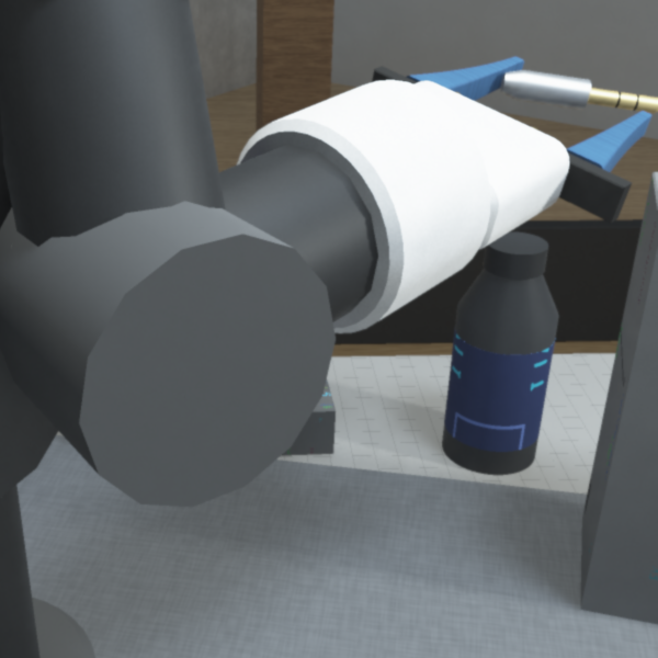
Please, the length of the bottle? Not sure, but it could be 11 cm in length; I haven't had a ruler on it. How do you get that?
Distance ≈ 52.3 cm
Edge pixels: (482, 472), (520, 233)
Size in pixels = √((520 - 482)² + (472 - 233)²) = 242 px
Focal length ≈ 1020 px
Real size = distance · size in pixels / focal length = 52.3 · 242 / 1020 = 12.4 cm
